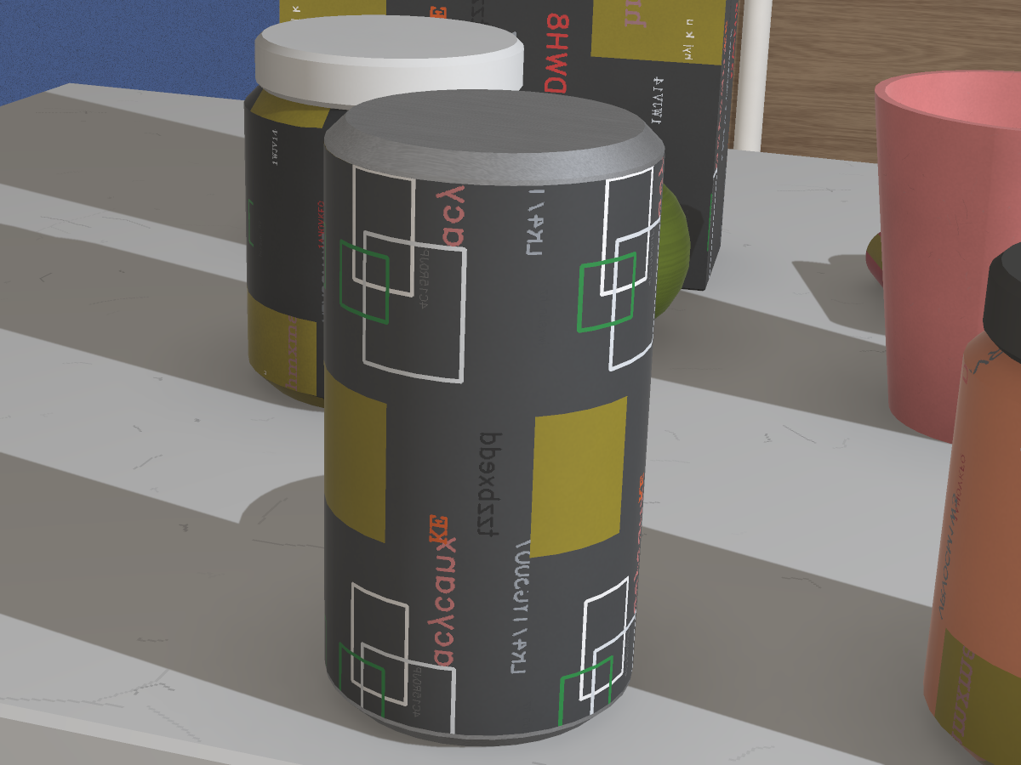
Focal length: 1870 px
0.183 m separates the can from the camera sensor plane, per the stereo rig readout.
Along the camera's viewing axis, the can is 0.183 m out.
